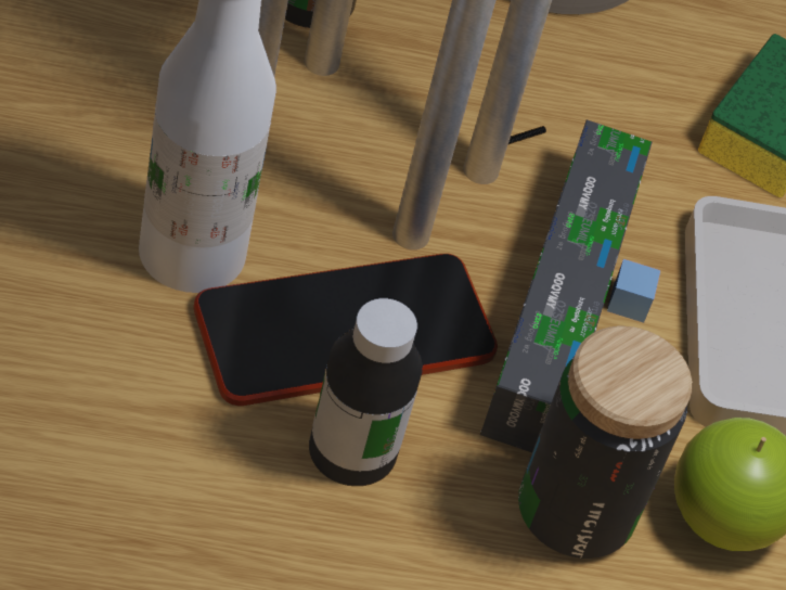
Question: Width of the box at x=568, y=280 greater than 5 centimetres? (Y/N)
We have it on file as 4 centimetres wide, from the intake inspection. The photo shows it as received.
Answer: N

